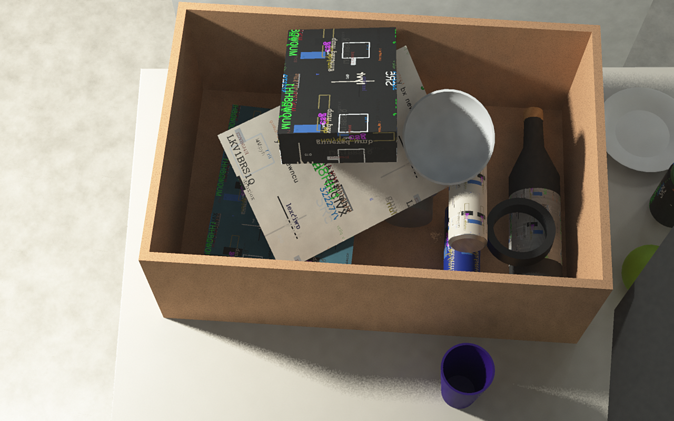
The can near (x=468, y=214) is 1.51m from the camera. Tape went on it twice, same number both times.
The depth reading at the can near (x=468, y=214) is 1.51m.
